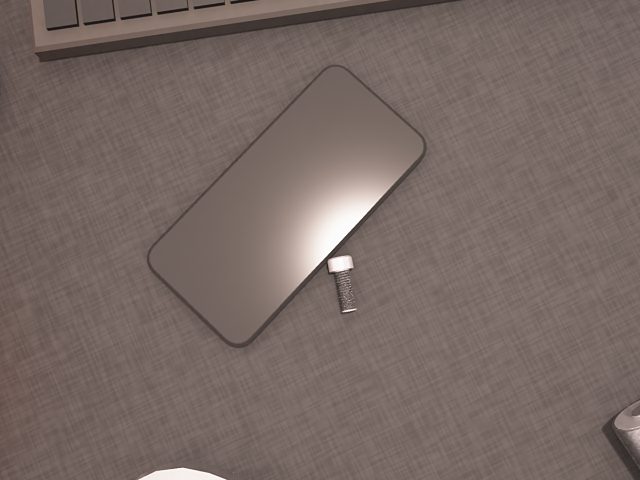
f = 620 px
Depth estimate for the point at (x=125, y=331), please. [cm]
Approximately 31.5 centimetres.

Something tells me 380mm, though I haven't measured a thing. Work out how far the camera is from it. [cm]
Approximately 31.5 centimetres.

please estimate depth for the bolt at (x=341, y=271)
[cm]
Approximately 30.9 centimetres.

